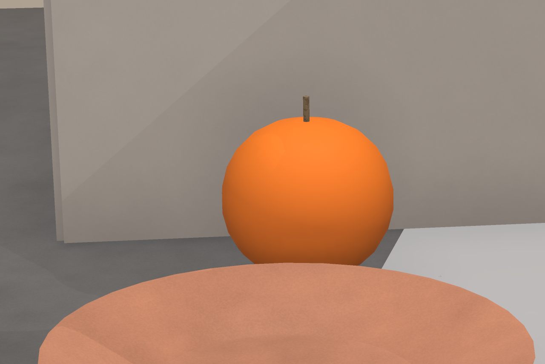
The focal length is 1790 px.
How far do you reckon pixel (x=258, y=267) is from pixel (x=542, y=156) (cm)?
About 16.3cm, straight-line.

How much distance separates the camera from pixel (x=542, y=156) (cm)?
Somewhere near 78.4cm.

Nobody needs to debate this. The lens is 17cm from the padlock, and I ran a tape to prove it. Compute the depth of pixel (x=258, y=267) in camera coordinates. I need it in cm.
About 68.7cm.

